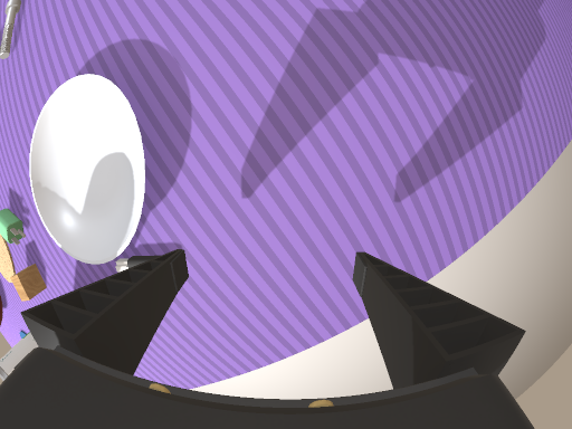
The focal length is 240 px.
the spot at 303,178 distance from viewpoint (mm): 152
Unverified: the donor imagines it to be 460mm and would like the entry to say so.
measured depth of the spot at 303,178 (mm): 152
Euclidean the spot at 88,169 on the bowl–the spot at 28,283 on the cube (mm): 189
